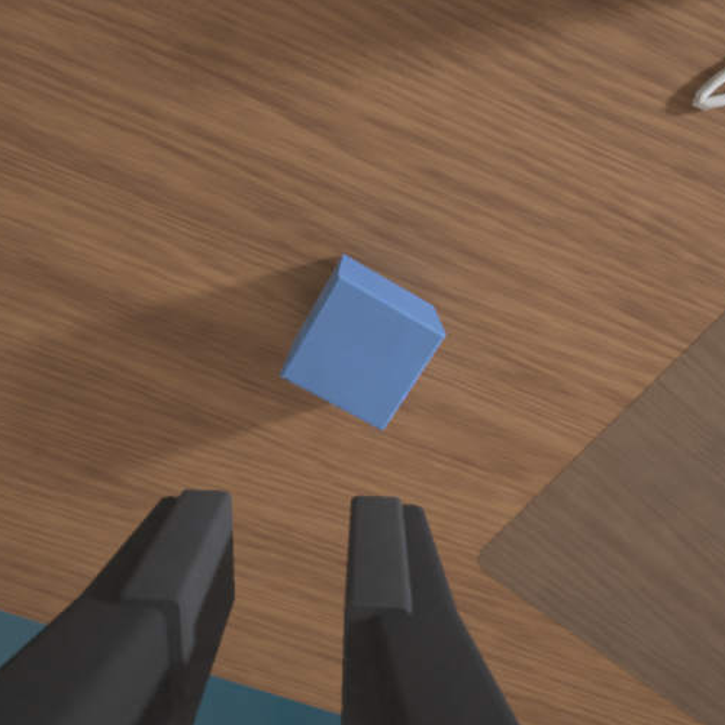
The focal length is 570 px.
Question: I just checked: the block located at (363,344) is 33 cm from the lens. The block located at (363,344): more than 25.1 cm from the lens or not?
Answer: Yep

